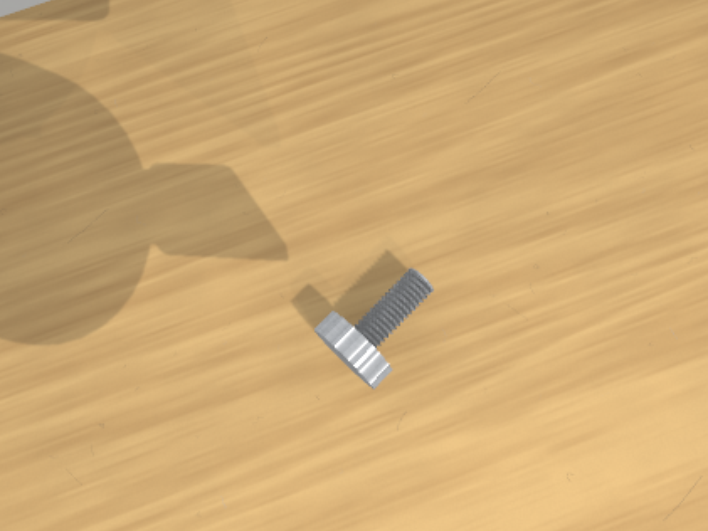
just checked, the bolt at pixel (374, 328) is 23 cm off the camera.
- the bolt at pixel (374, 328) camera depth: 23 cm
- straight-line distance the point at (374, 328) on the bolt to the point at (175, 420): 8.1 cm
